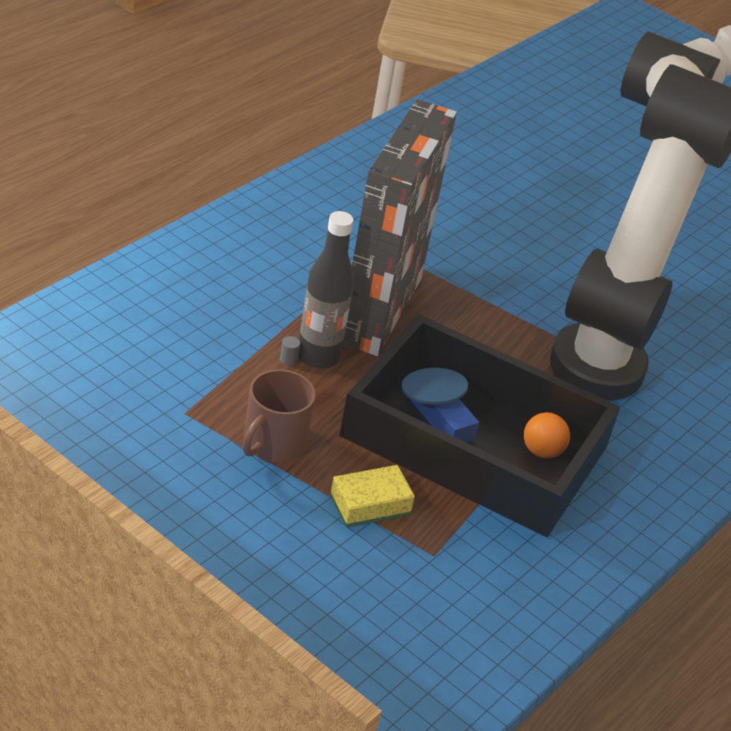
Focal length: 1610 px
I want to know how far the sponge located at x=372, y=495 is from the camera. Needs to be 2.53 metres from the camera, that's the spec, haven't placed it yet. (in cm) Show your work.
True size ≈ 9.5 cm
Edges: (334, 503), (410, 488)
Apparent size = √((410 − 334)² + (503 − 488)²) = 77 px
Depth = focal length × true size ÷ apparent size = 1610 × 9.5 ÷ 77 = 198.6 cm
